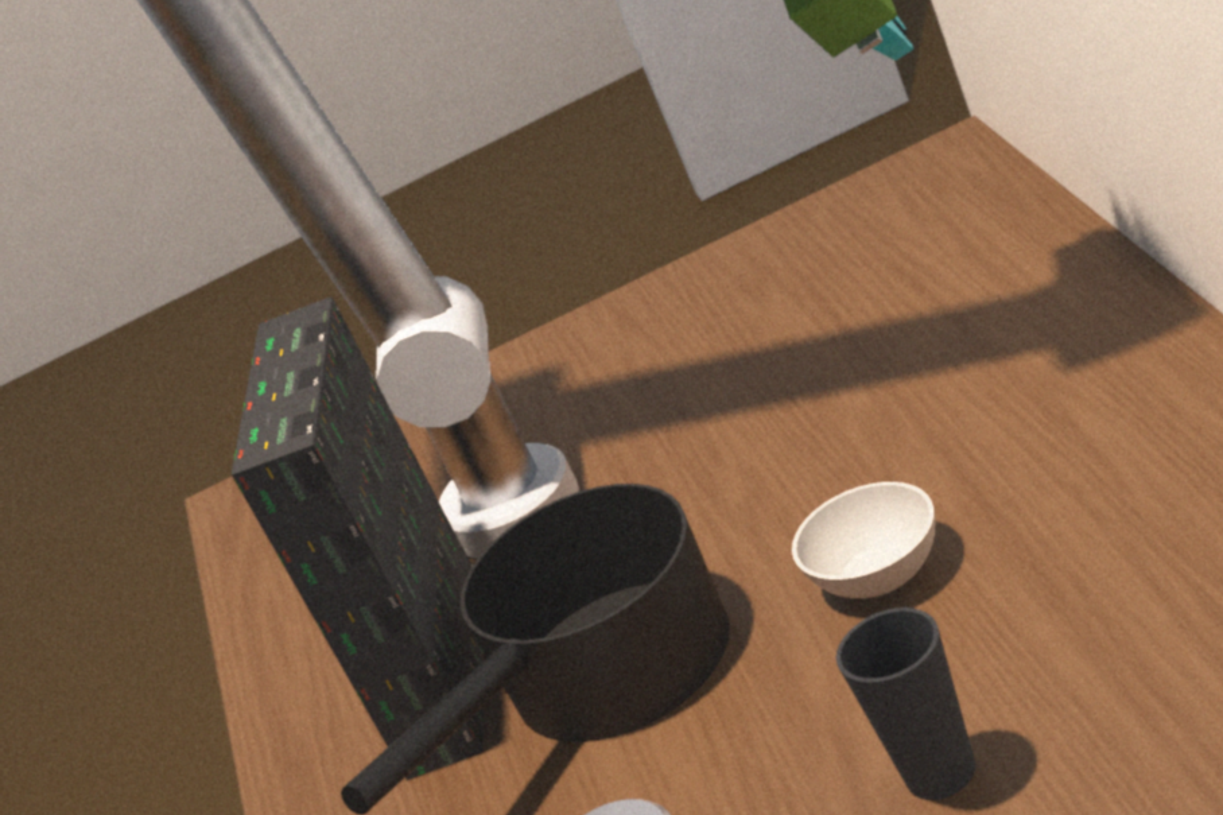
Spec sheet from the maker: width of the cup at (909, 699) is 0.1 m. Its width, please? 0.1 m
